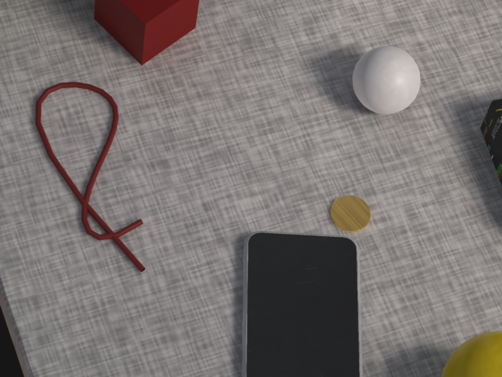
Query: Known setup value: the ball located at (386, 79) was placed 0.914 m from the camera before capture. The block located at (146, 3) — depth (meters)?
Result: 0.91 m from the camera.
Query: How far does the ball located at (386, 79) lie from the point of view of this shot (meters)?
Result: Using the given value, 0.914 m.
